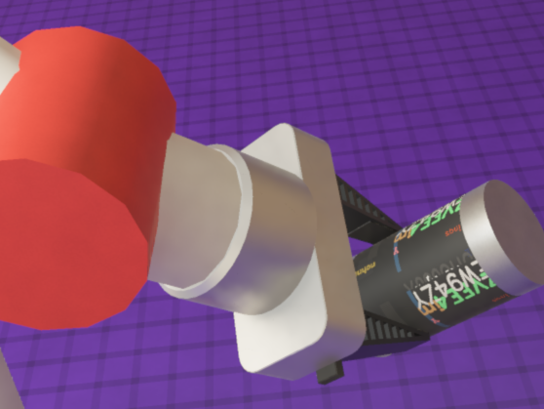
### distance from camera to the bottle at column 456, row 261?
Roughly 45.2 centimeters

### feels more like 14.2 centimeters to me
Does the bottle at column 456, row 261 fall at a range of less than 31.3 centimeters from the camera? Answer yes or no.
No

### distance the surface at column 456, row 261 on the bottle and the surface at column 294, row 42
Roughly 105.9 centimeters

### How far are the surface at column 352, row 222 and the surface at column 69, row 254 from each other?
Roughly 20.8 centimeters

